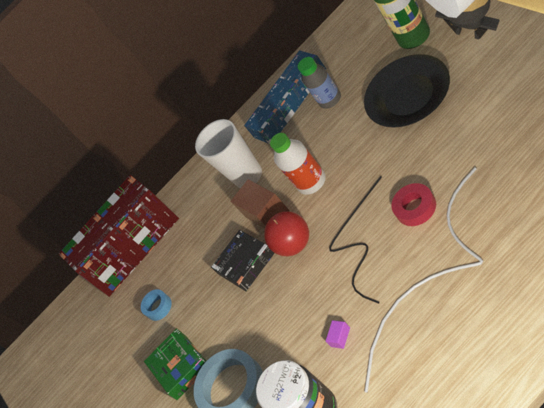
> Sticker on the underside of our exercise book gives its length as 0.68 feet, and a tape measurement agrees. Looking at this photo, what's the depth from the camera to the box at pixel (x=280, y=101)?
The distance between the lens and the box at pixel (x=280, y=101) is 5.3 feet.
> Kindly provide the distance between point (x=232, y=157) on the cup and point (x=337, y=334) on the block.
A straight line from point (x=232, y=157) on the cup to point (x=337, y=334) on the block would be 1.2 feet long.
